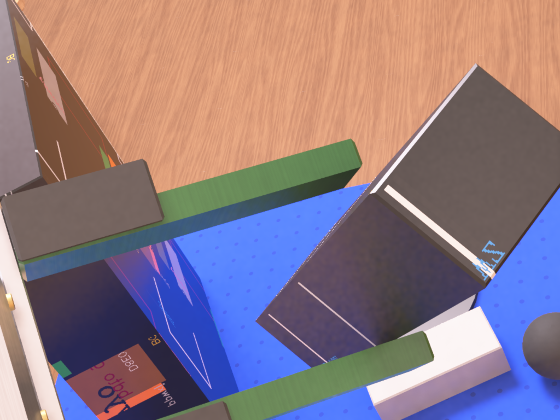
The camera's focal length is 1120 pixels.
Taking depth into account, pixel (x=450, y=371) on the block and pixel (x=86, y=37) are 233 centimeters apart.
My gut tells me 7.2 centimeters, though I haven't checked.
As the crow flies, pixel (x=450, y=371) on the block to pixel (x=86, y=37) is 233 centimeters.
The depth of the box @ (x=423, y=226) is 26.3 centimeters.
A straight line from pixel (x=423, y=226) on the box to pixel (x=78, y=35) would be 272.1 centimeters long.
